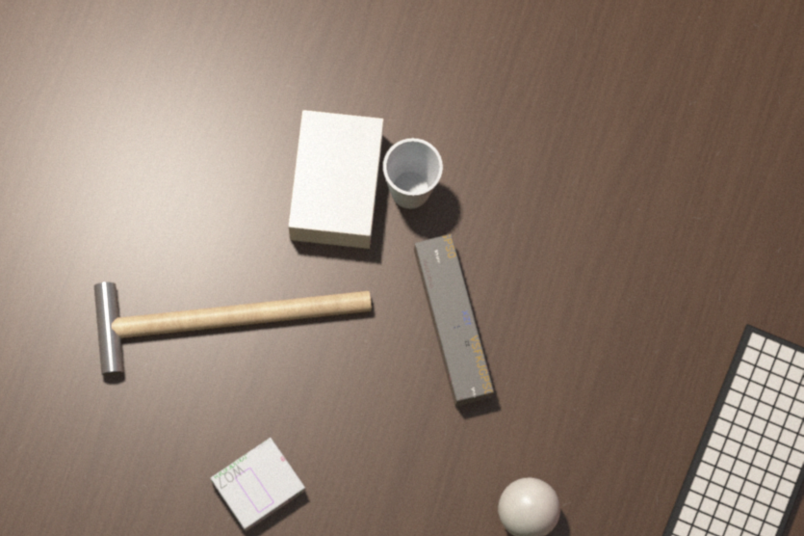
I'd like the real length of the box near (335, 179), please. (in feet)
0.5 ft
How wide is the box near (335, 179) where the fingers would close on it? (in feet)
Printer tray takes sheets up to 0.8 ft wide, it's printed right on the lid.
0.3 ft
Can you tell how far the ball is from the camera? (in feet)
7.2 ft
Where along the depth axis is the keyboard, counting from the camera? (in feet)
7.4 ft
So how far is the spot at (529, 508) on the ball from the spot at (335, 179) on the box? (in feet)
1.5 ft
